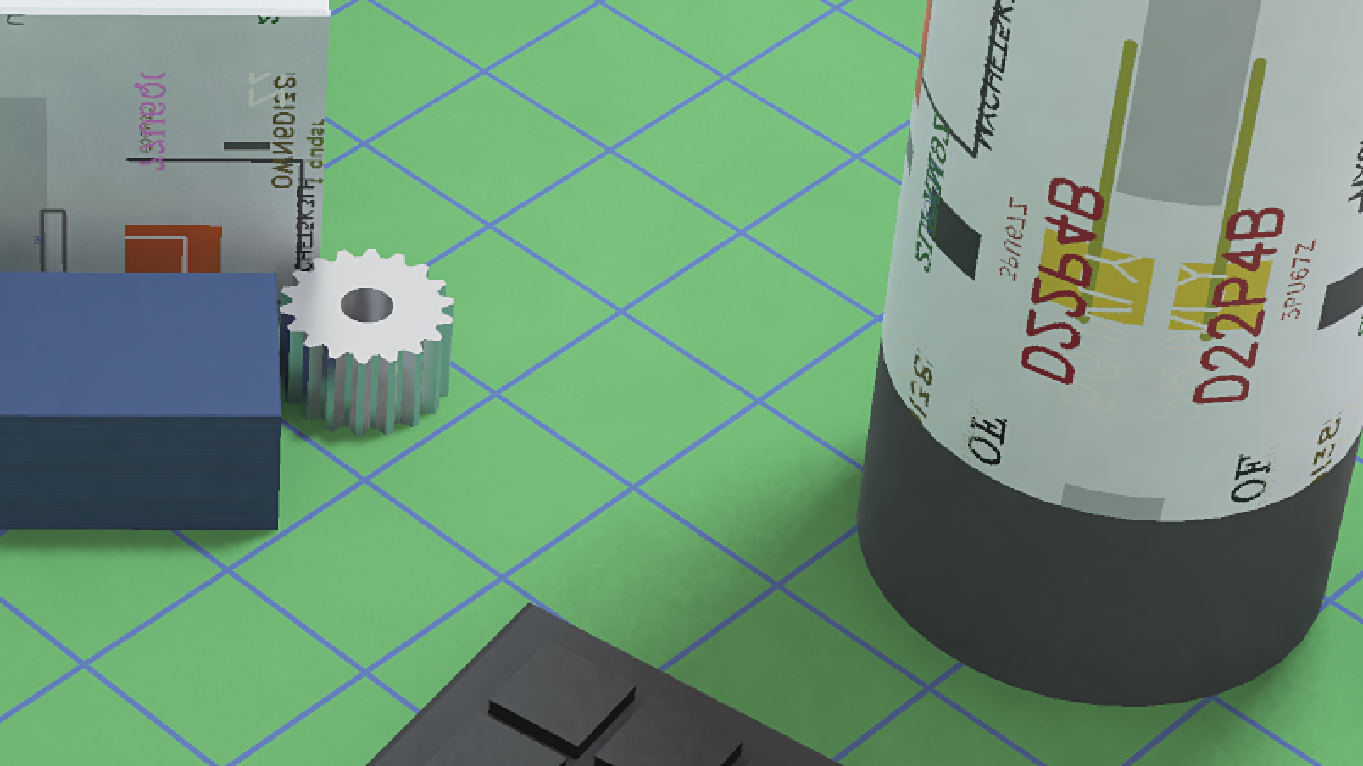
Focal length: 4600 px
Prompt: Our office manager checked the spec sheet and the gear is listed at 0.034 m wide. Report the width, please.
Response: 0.034 m

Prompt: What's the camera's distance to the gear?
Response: ~0.913 m

